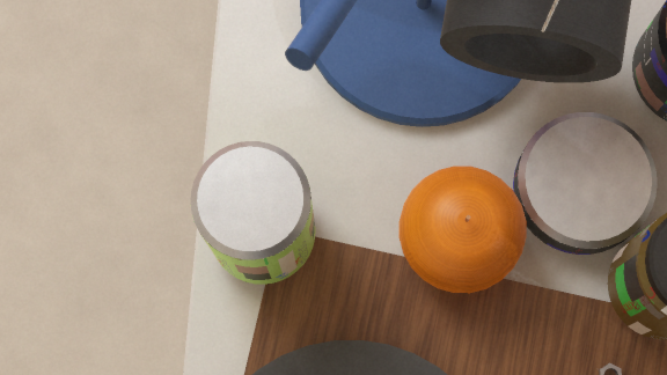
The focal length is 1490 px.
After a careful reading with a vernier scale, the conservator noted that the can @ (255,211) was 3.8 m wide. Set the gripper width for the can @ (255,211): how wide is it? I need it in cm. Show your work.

3.8 m can't be right, so I'll go by the picture.
Depth: about 80.7 cm
Endpoints: (204, 238), (308, 186)
Span in the image = sqrt((308 - 204)^2 + (238 - 186)^2) = 116 px
Real span = depth * span in the image / focal length = 80.7 * 116 / 1490 = 6.3 cm
